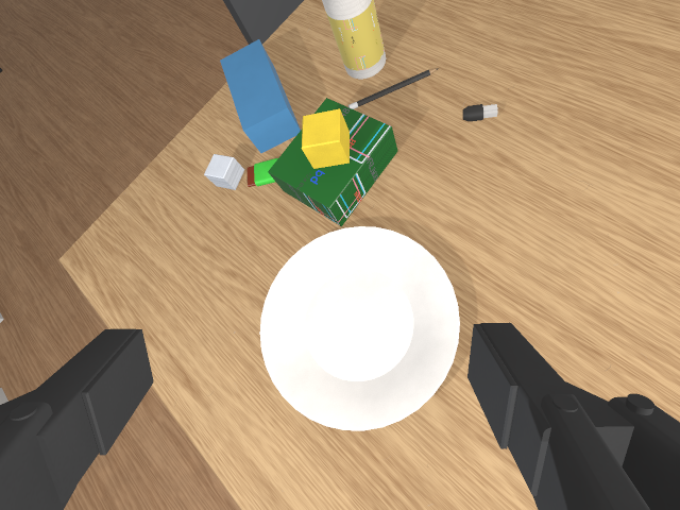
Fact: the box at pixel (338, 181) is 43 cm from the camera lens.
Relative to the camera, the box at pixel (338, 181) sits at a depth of 43 cm.
